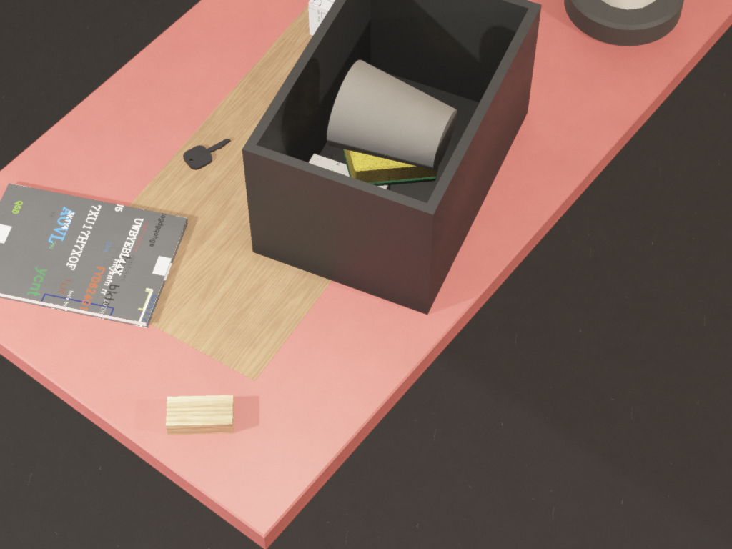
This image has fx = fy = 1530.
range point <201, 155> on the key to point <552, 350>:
2.7 feet
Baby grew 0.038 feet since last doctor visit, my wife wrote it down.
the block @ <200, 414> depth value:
4.9 feet
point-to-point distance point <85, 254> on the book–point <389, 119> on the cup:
1.2 feet
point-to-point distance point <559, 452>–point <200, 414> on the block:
2.9 feet
